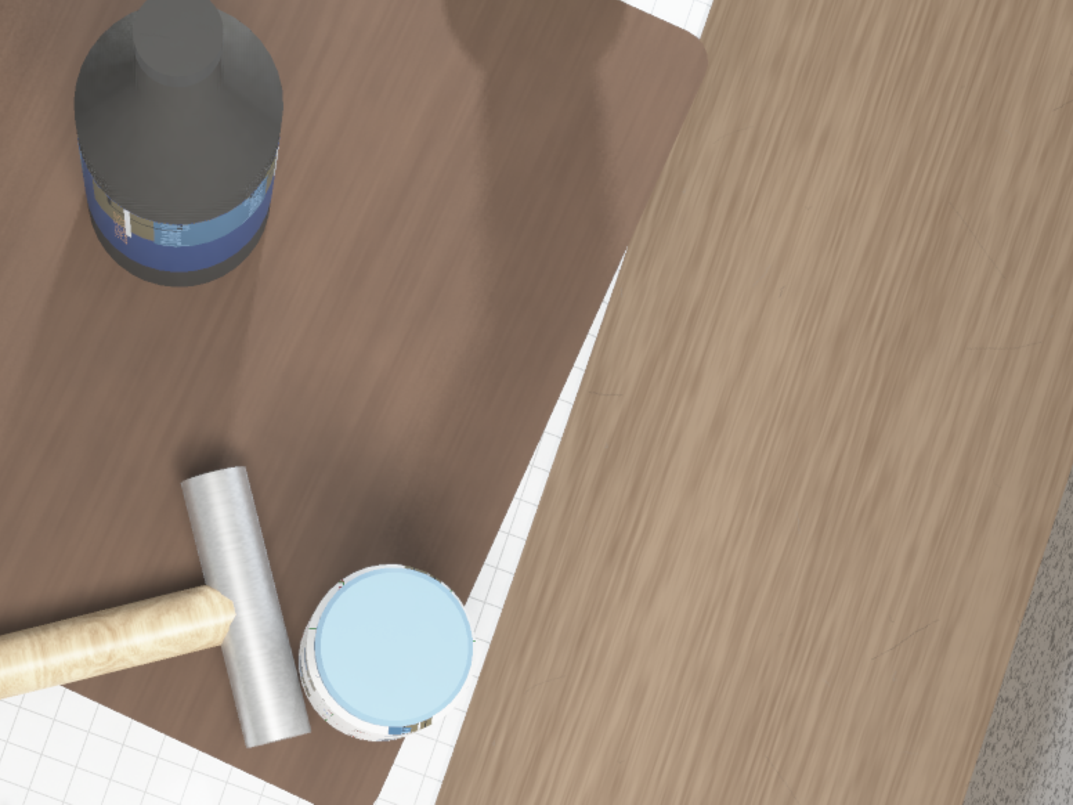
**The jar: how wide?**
~0.07 meters

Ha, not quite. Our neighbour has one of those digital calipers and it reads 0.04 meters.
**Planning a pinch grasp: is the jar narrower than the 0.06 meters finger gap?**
yes

